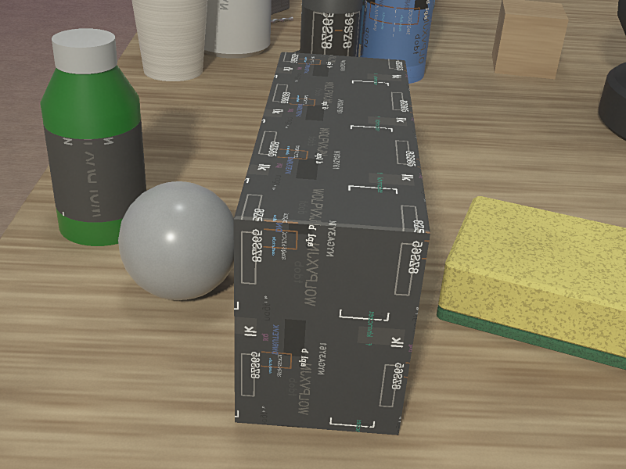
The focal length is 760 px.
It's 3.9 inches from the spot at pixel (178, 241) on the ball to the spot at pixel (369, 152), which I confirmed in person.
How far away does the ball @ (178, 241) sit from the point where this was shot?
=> The depth is 13.5 inches.
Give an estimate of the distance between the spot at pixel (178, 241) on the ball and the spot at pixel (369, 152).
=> No need to estimate: it's 3.9 inches.
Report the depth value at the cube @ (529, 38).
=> That's 26.4 inches.
